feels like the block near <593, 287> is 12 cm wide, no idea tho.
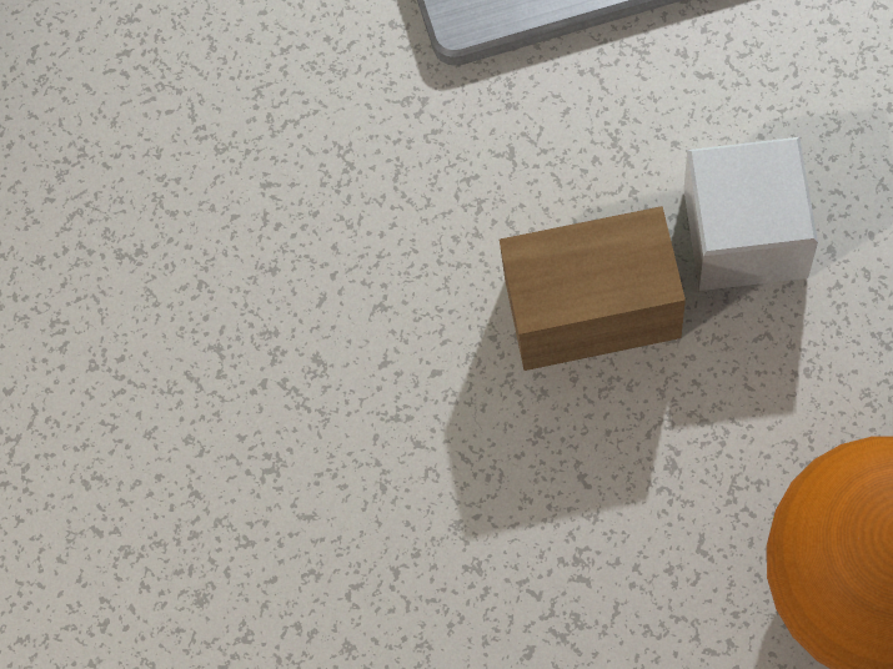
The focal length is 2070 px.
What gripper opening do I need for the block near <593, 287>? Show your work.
Distance from the camera: about 73.0 cm
Edge pixels: (510, 305), (677, 270)
Apparent size = sqrt((677 - 510)^2 + (305 - 270)^2) = 171 px
True size = distance from the camera * apparent size / focal length = 73.0 * 171 / 2070 = 6.0 cm
